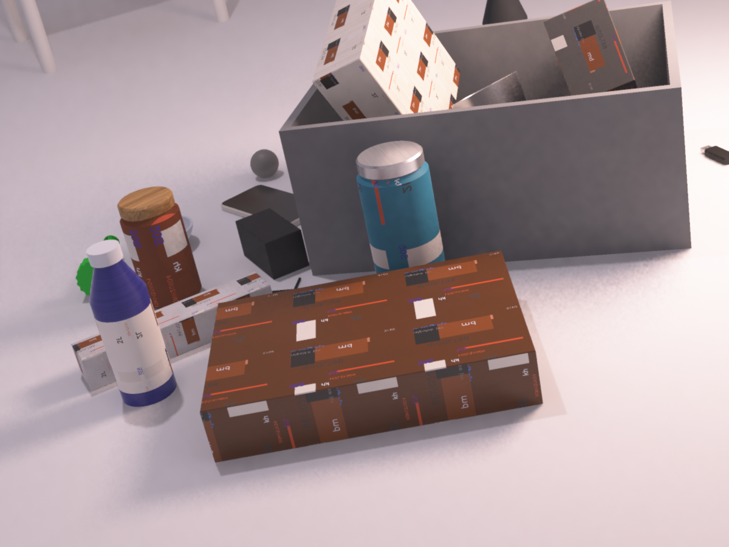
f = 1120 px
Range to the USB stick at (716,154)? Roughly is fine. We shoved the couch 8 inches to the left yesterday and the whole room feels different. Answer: Roughly 51 inches from the viewpoint.
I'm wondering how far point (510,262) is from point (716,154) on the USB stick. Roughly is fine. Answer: I get 12 inches.
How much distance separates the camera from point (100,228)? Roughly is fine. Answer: Maybe 58 inches.
